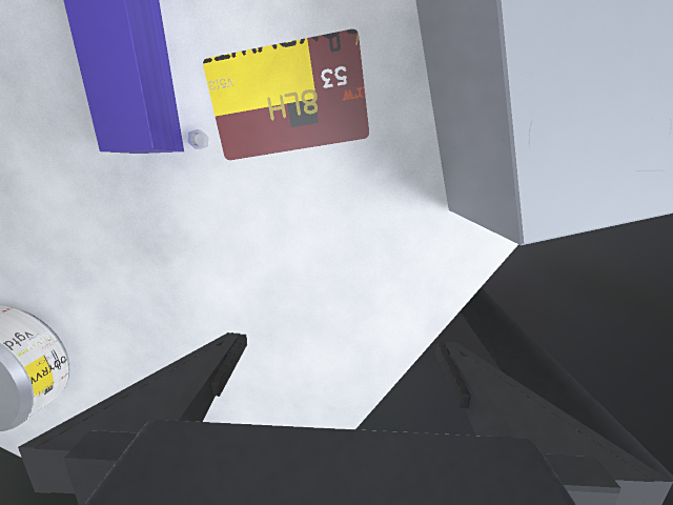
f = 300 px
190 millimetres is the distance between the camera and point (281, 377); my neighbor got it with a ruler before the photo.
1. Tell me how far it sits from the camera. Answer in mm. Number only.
190
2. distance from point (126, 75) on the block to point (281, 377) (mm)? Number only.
173
